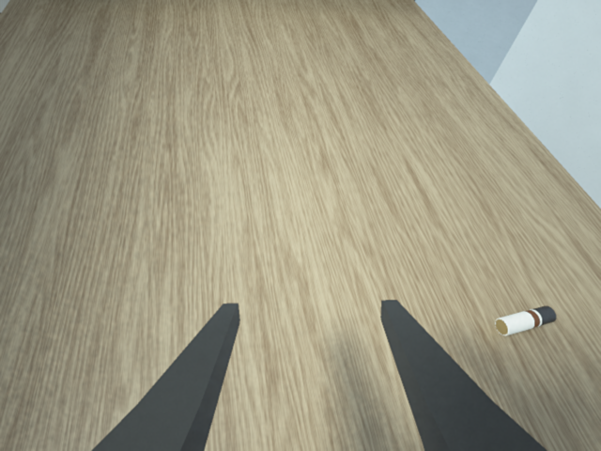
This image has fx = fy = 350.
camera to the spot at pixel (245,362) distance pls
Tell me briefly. 0.259m or so.
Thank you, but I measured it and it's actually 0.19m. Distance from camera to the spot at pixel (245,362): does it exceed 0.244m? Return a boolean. False
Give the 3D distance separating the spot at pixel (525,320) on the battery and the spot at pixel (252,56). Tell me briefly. Straight line: 0.352m.
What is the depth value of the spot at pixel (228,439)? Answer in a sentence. The depth is 0.168m.
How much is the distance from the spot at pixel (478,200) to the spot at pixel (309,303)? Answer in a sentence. It comes to 0.169m.
